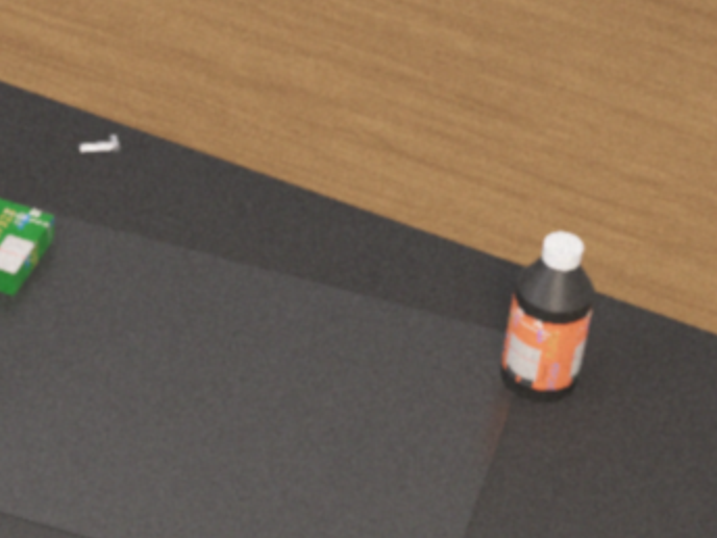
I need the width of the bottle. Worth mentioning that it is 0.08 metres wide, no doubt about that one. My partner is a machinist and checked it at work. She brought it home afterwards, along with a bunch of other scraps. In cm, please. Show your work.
True size = 8.0 cm, as given
Answer: 8.0 cm
